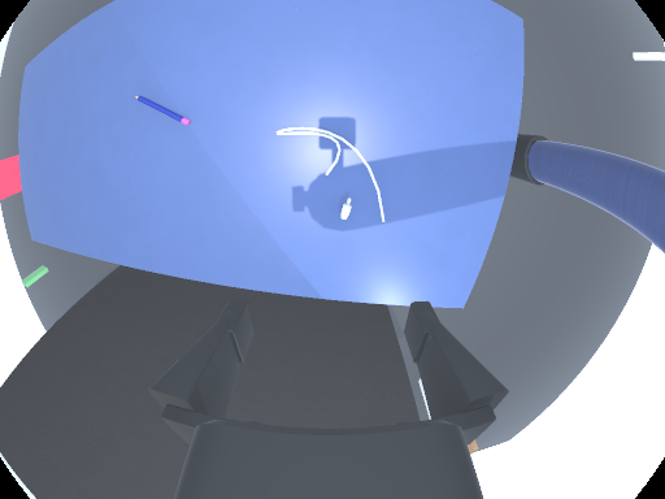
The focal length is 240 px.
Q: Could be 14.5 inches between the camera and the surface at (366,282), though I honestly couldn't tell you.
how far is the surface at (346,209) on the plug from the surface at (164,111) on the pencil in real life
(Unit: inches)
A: That's roughly 13.1 inches.
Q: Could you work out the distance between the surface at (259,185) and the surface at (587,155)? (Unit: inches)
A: Looks like 18.4 inches.
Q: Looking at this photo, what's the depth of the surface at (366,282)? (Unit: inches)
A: Around 16.2 inches.
